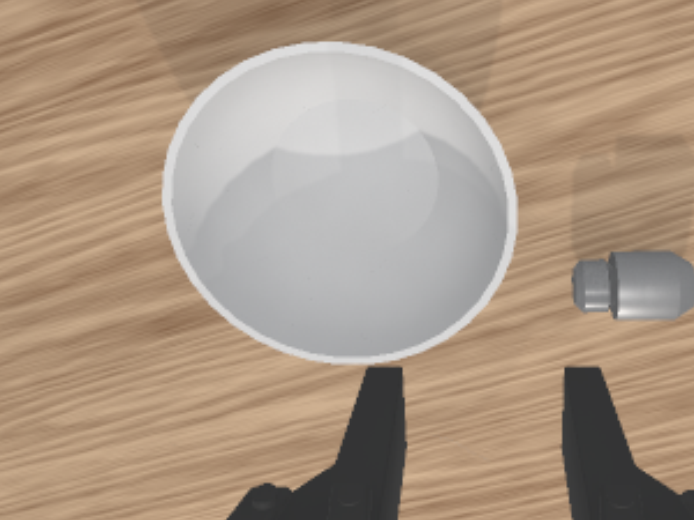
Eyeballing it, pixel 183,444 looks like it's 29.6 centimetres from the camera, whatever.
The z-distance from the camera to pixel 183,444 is 34.6 centimetres.
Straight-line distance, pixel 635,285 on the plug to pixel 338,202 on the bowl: 10.8 centimetres.
